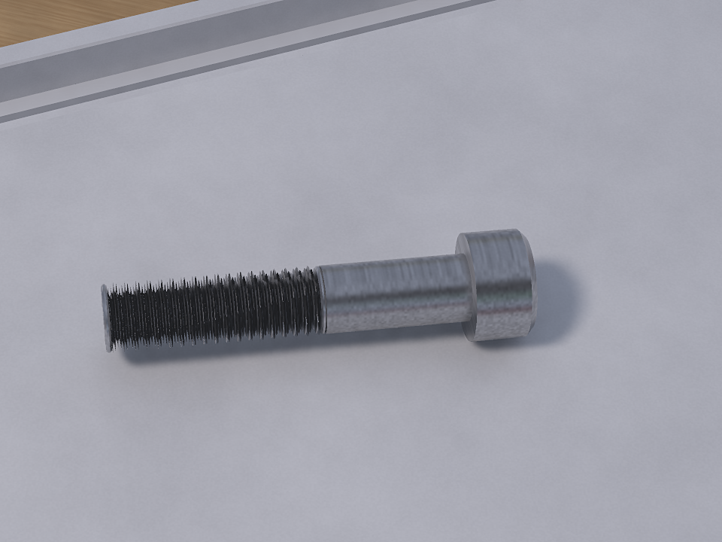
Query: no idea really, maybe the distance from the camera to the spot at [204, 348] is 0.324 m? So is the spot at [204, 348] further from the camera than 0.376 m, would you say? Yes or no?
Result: Yes
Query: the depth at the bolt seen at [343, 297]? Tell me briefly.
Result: The camera is 0.566 m from the bolt seen at [343, 297].
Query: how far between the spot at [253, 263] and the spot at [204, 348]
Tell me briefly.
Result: Around 0.035 m, point to point.
